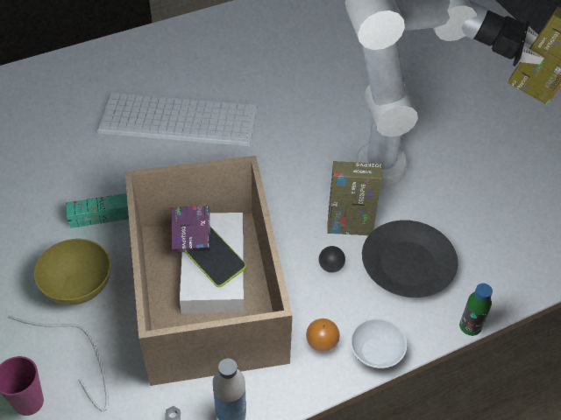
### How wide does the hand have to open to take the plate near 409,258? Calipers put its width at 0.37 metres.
0.37 metres

